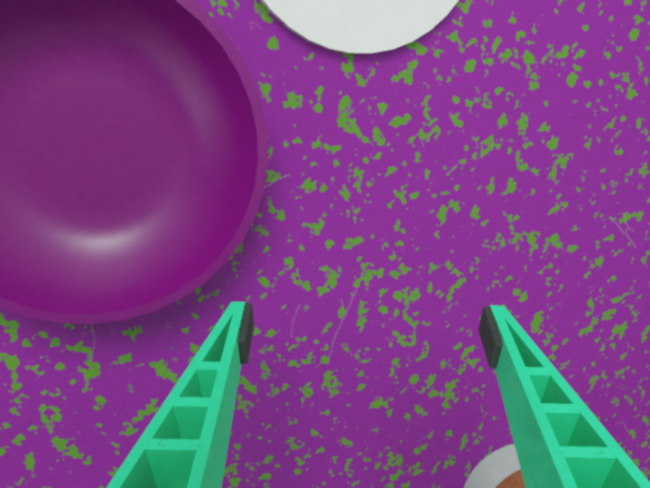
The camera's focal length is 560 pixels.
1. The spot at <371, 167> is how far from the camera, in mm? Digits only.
202
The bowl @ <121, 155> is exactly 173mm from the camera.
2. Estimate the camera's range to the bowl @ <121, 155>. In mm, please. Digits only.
173
